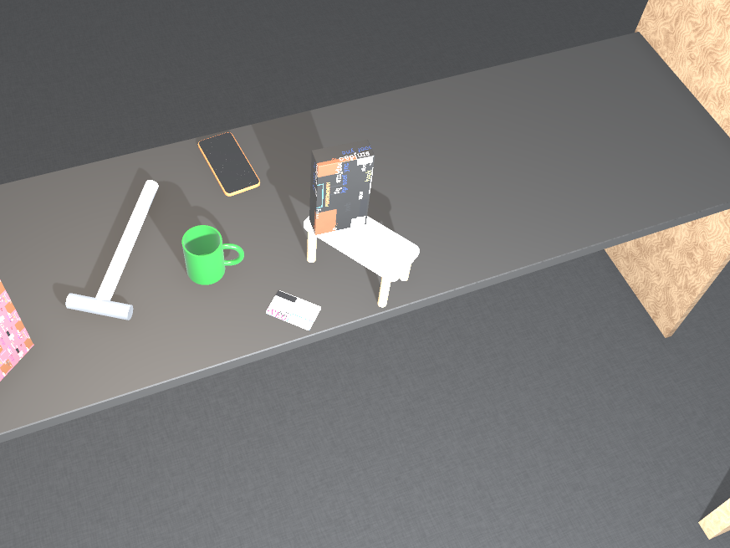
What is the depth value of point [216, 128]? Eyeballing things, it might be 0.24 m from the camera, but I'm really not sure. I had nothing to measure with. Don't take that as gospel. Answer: 2.54 m
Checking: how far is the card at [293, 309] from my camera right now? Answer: 1.48 m
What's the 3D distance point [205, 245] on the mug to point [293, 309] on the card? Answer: 0.2 m
